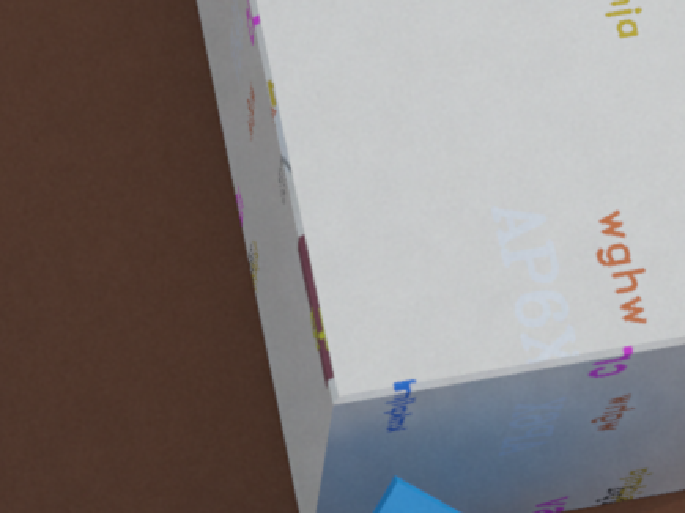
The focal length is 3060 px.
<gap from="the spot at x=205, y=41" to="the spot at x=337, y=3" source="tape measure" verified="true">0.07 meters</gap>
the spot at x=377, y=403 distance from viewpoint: 0.34 meters
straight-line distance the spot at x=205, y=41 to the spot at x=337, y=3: 0.07 meters
